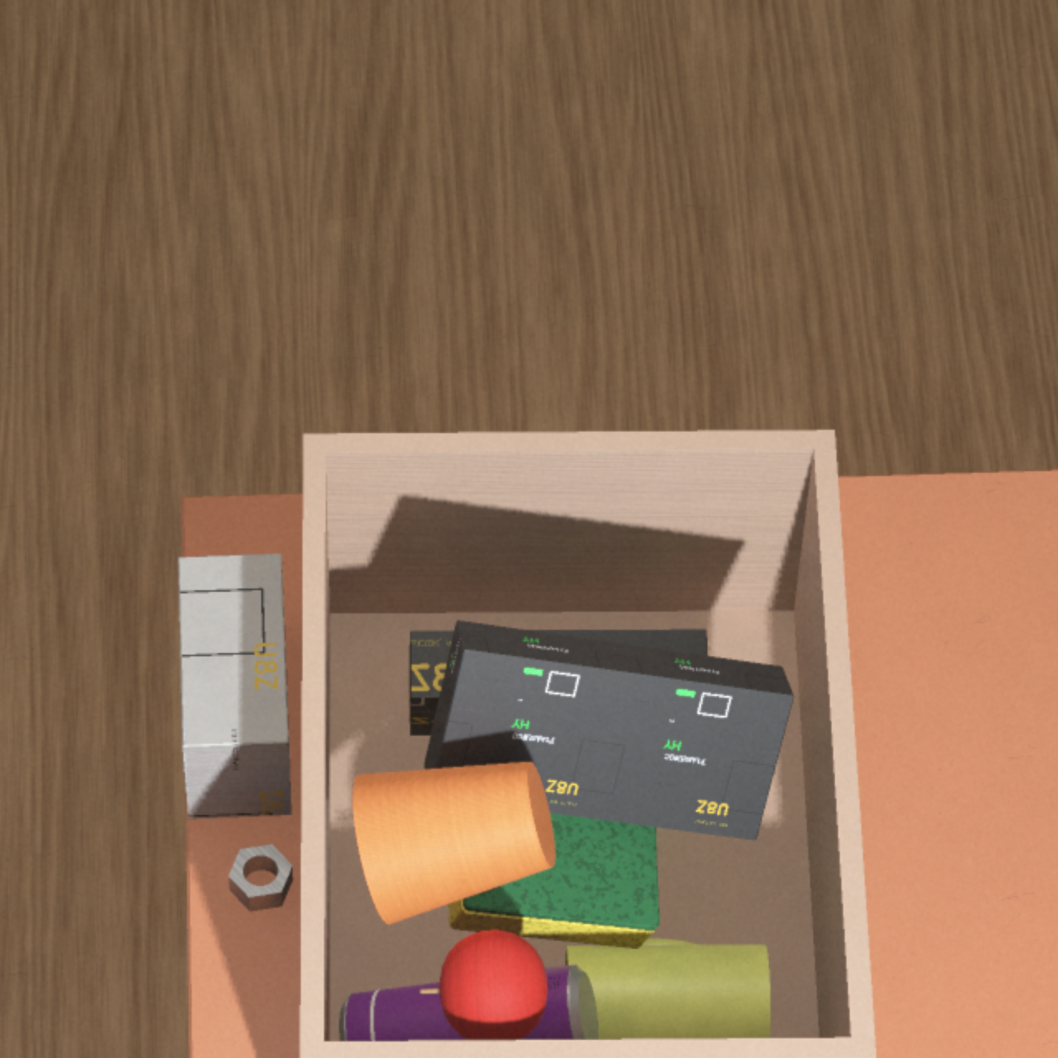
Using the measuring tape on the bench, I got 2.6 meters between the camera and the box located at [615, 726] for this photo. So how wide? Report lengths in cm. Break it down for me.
Distance from the camera = 260.0 cm (your figure)
Edge pixels: (596, 817), (620, 644)
Size in pixels = √((620 - 596)² + (817 - 644)²) = 175 px
Focal length ≈ 4750 px
Actual size = distance from the camera × size in pixels / focal length = 260.0 × 175 / 4750 = 9.6 cm
